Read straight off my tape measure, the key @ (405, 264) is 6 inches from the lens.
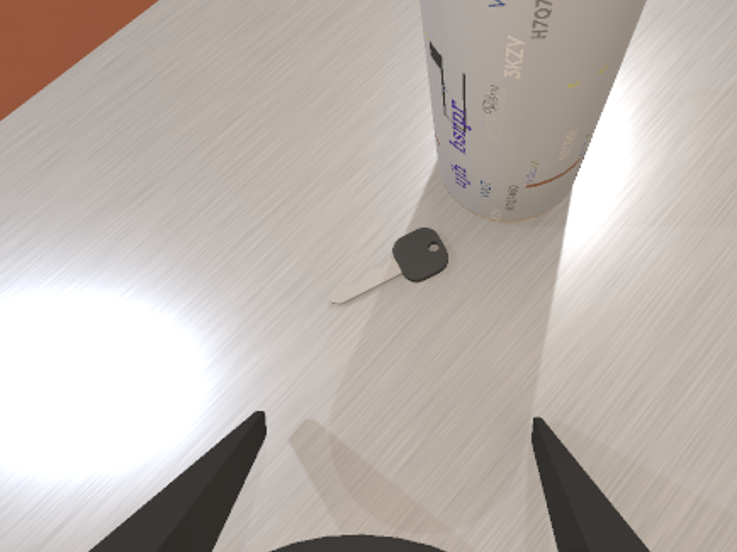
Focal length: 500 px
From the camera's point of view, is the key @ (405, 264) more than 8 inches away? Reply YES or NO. NO
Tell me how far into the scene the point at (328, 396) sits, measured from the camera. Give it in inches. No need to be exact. 6 inches
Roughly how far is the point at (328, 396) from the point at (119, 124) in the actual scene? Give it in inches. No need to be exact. 5 inches
